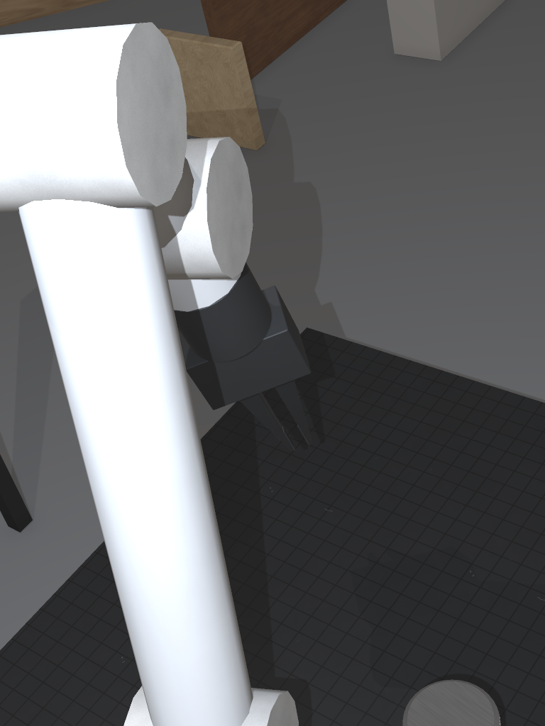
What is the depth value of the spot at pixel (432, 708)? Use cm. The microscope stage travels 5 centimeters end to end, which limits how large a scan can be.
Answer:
around 93.4 centimeters
